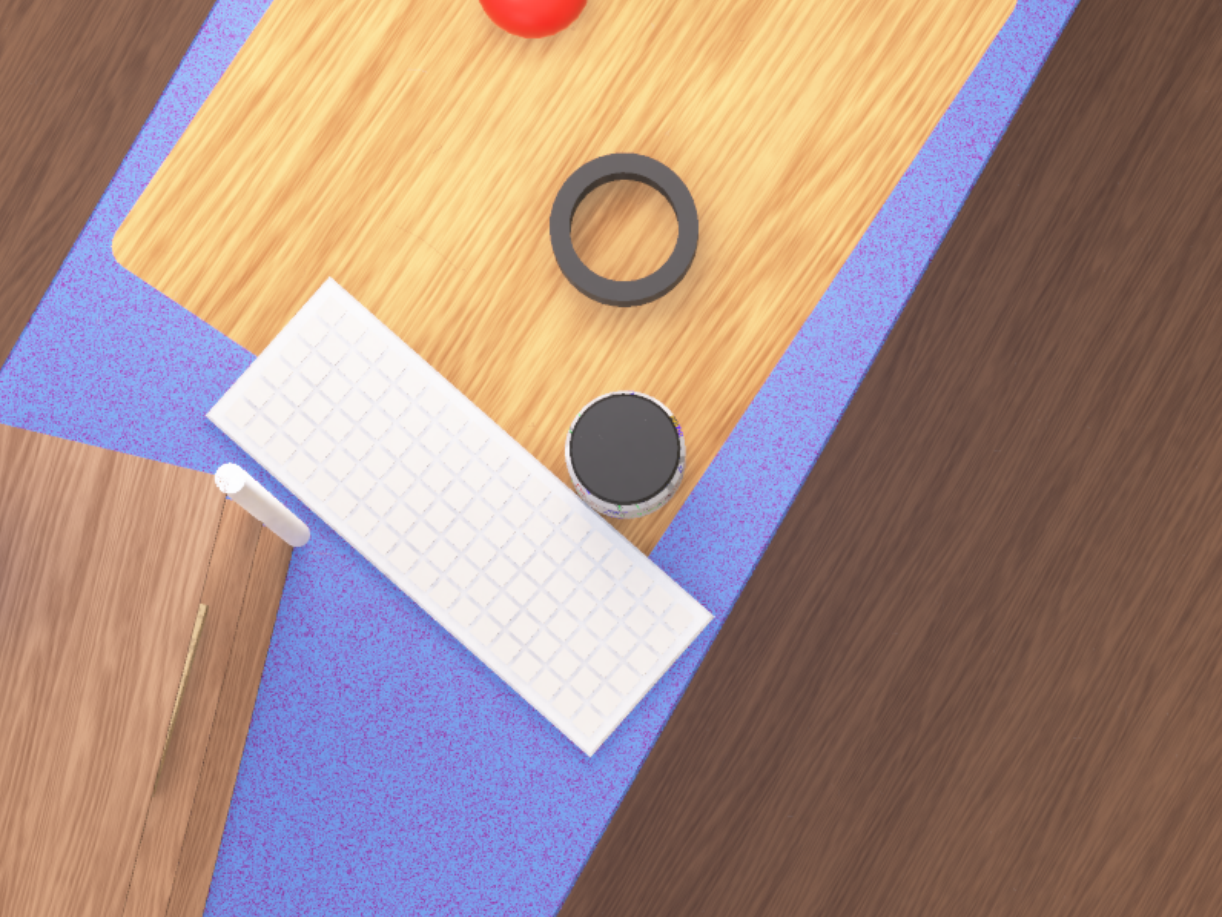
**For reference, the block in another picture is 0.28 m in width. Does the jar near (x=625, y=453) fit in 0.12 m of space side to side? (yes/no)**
Yes.

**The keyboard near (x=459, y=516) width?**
About 0.13 m.

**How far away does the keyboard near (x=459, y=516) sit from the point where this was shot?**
About 4.37 m.

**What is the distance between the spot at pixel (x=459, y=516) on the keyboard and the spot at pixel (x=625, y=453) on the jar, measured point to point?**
About 0.16 m.

